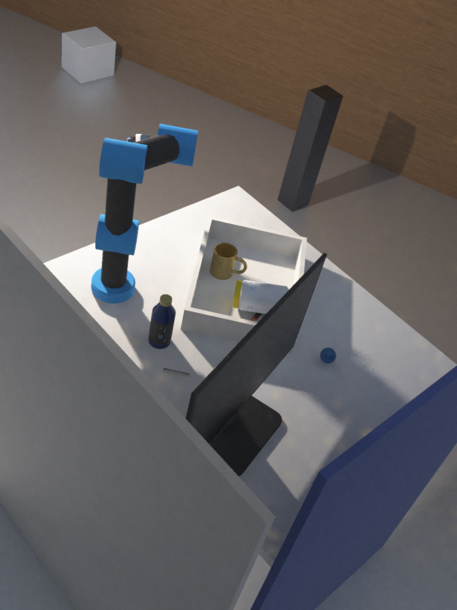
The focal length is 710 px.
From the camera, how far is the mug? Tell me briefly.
Depth: 6.5 ft.
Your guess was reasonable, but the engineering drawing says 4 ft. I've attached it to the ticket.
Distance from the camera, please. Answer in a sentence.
It's 4 ft away.
